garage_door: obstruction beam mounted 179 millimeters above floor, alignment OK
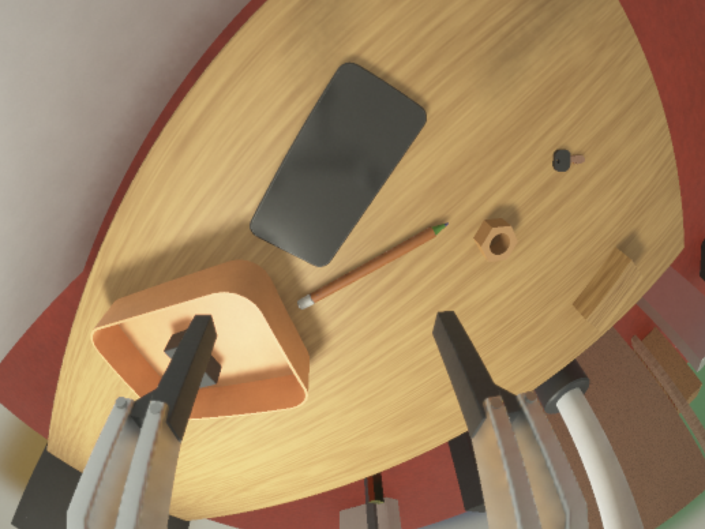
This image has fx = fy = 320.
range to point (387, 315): 299 millimeters
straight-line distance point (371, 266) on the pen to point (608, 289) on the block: 276 millimeters
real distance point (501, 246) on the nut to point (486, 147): 87 millimeters
